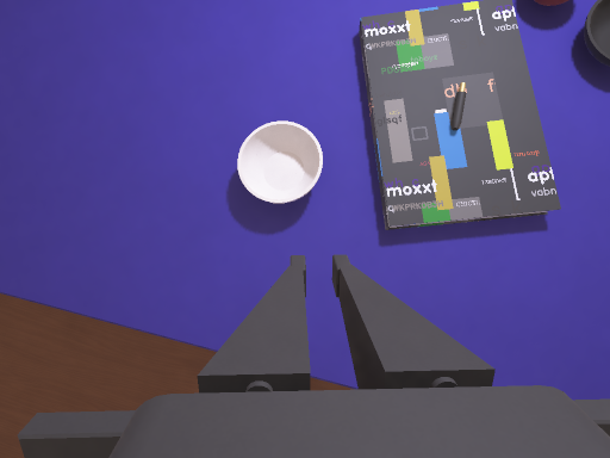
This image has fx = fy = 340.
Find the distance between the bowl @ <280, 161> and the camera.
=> Close to 34.4 centimeters.
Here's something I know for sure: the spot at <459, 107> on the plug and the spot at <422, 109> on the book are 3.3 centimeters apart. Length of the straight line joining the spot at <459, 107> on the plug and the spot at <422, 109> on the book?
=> It comes to 3.3 centimeters.
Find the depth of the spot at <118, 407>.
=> The depth is 99.3 centimeters.
